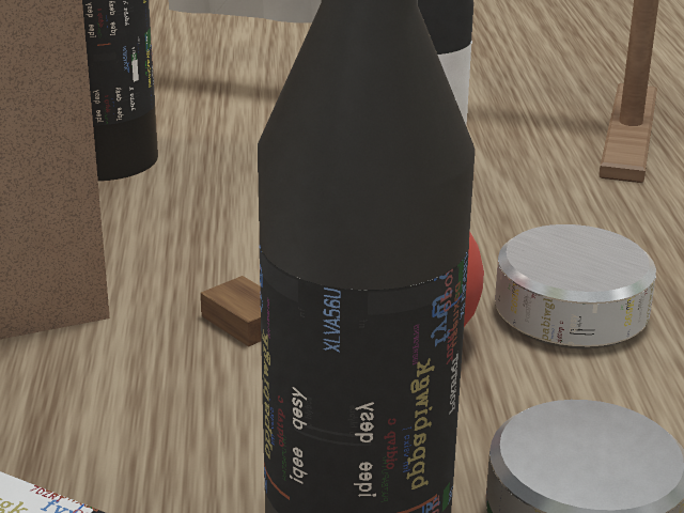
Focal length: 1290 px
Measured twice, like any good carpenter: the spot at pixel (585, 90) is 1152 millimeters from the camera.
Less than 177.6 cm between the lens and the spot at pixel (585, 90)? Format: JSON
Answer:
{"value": true}
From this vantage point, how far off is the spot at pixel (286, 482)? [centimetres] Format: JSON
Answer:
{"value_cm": 55.1}
